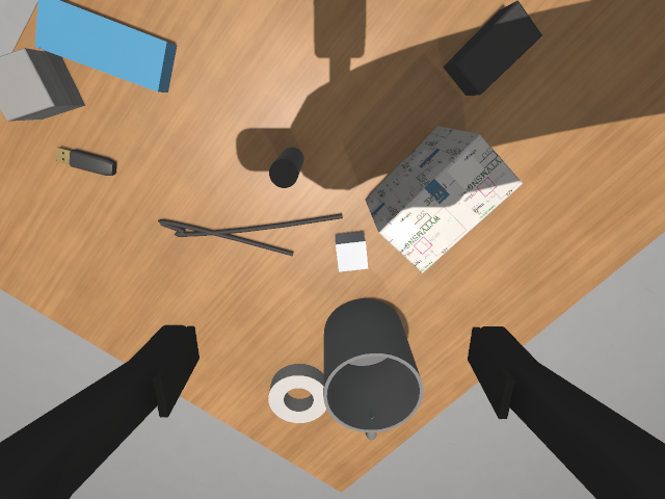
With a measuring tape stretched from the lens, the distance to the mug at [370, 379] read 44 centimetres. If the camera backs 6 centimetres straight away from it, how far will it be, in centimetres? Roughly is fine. That comes to 50 centimetres.
